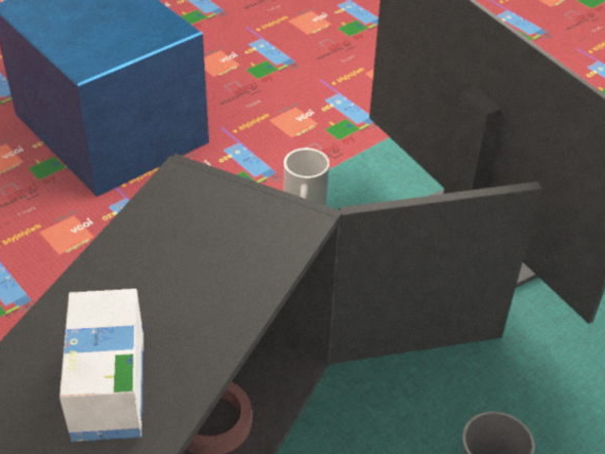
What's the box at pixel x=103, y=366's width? Around 7.3 cm across.
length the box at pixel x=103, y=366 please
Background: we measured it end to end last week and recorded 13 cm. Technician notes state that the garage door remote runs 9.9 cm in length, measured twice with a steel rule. It's 13 cm, as stated.
